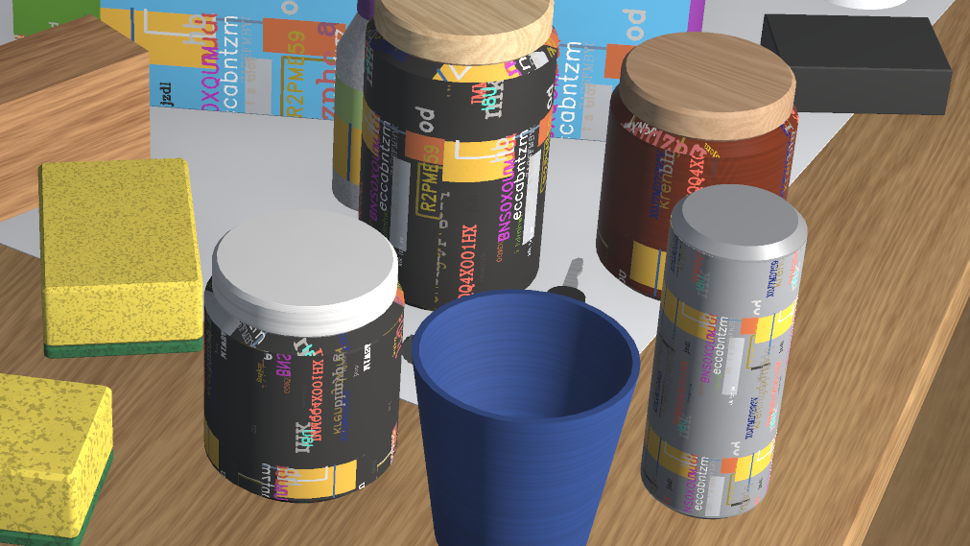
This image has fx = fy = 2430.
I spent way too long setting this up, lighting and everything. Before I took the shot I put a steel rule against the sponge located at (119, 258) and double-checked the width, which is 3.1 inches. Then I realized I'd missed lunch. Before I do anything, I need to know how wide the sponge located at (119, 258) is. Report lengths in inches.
The physical width of the sponge located at (119, 258) comes out to 3.1 inches.
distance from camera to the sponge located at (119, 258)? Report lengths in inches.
The distance from the camera to the sponge located at (119, 258) is 47.8 inches.
